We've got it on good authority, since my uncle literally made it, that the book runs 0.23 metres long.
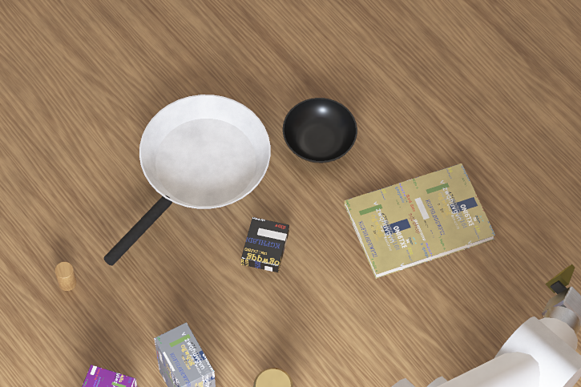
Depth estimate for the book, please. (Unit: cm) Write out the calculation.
Physical size ~ 23.0 cm (your figure)
Edge pixels: (359, 239), (478, 200)
Size in pixels = sqrt((478 - 359)**2 + (239 - 200)**2) = 125 px
Focal length ~ 1600 px
Distance = focal length * physical size / size in pixels = 1600 * 23.0 / 125 = 294.4 cm
